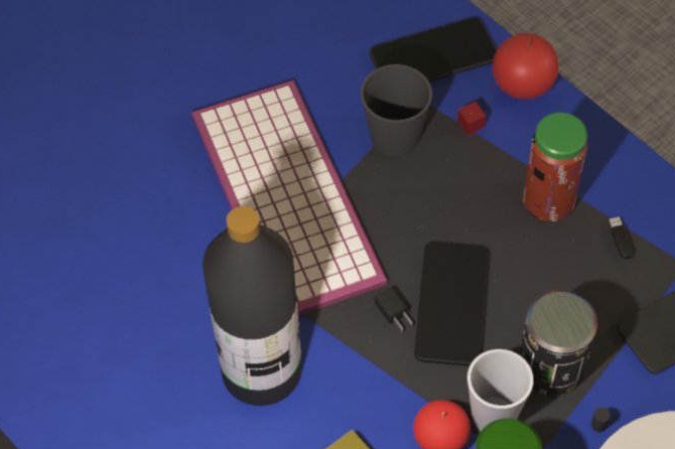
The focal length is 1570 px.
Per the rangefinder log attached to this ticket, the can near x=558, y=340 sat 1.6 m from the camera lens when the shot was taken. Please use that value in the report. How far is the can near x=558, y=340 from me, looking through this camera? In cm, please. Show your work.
Depth = 160.0 cm (your figure)
So the depth is 160.0 cm.
